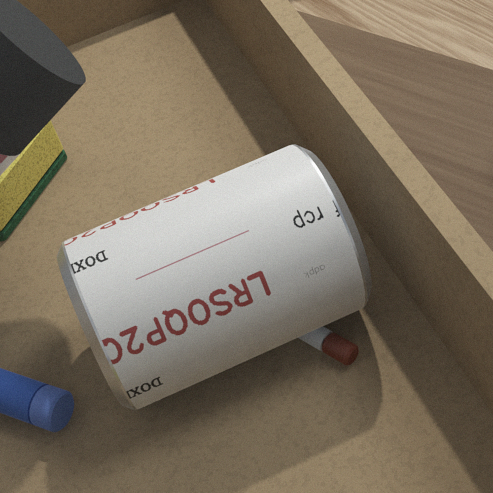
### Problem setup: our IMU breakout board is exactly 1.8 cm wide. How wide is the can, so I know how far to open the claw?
7.2 cm

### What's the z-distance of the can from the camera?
34.1 cm

